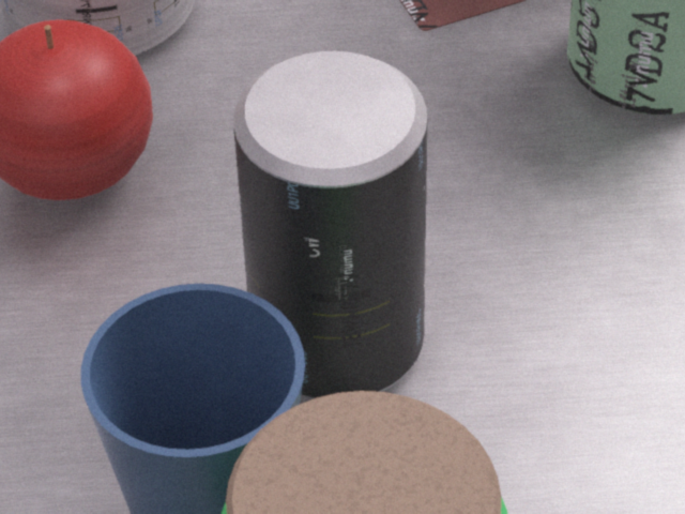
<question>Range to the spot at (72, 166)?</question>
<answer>approx. 79.3 centimeters</answer>
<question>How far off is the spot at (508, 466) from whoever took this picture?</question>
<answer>approx. 73.8 centimeters</answer>
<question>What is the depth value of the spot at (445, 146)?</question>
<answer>approx. 85 centimeters</answer>
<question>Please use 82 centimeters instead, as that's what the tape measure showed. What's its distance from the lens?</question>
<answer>82 centimeters</answer>
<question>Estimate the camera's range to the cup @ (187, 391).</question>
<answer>approx. 68.8 centimeters</answer>
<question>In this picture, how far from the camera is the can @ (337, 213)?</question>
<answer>approx. 65.6 centimeters</answer>
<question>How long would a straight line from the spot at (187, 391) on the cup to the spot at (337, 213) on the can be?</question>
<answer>approx. 8.4 centimeters</answer>
